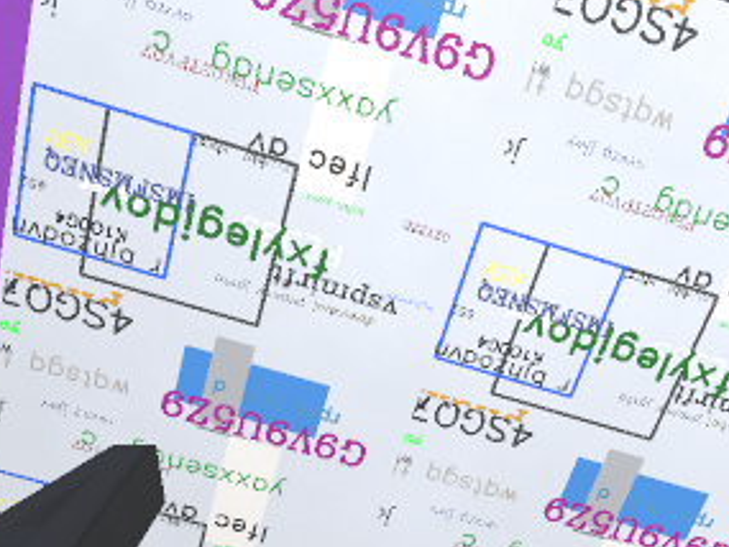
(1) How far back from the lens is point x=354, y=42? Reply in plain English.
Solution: The depth of point x=354, y=42 is 13.1 centimetres.
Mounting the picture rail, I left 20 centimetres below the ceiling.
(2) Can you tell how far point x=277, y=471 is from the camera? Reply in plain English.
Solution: Seen from the camera, point x=277, y=471 lies at a depth of 16.4 centimetres.
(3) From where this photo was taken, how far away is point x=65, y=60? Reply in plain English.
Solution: Point x=65, y=60 sits 13.9 centimetres from the camera.
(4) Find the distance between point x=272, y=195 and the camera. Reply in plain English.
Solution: Along the camera's viewing axis, point x=272, y=195 is 14.3 centimetres out.
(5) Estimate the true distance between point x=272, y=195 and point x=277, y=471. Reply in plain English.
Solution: Straight-line distance, point x=272, y=195 to point x=277, y=471: 6.1 centimetres.
